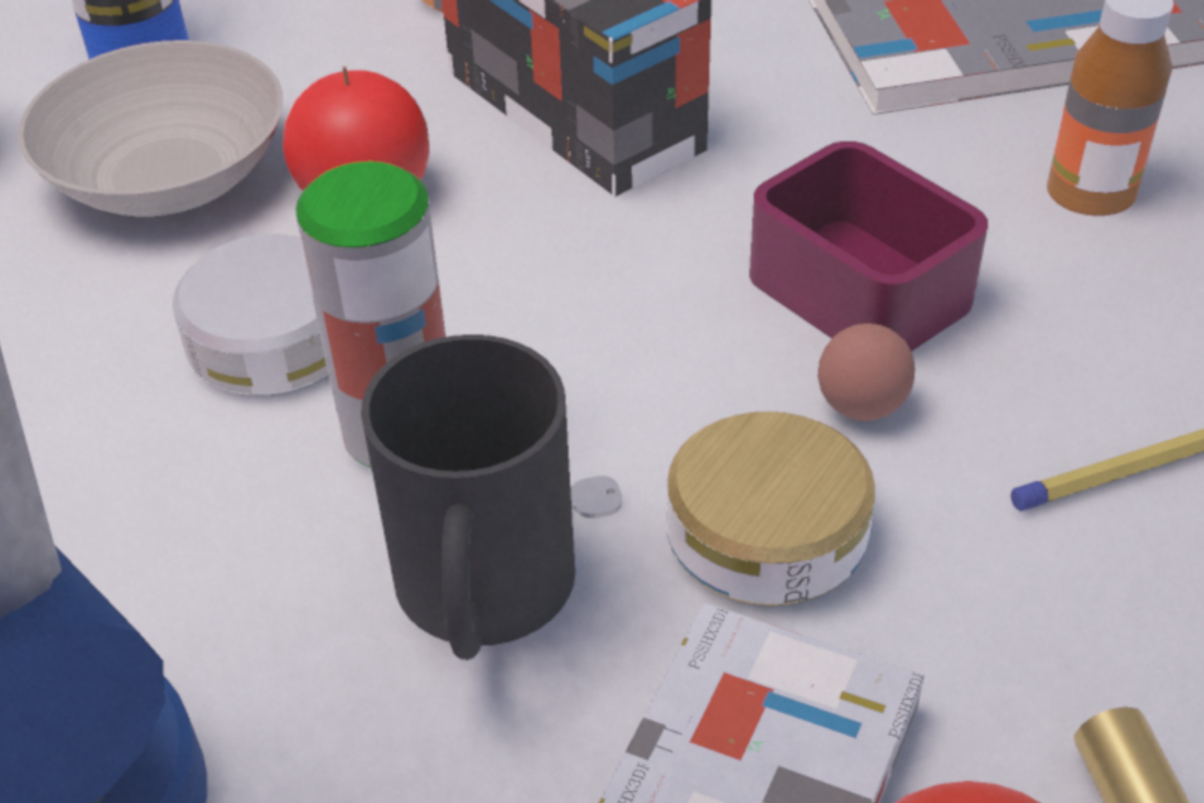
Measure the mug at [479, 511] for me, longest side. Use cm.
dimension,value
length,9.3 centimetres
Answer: 9.3 centimetres
